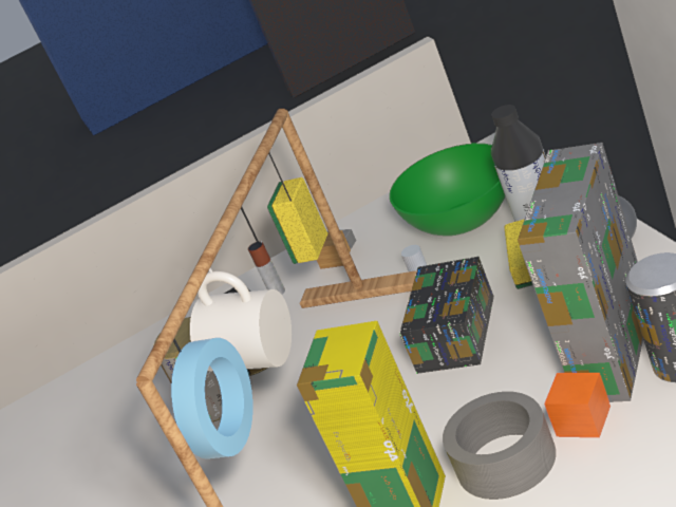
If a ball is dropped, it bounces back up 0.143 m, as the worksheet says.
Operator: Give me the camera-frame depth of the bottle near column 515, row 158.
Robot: 1.562 m
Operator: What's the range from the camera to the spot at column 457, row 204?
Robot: 1.739 m
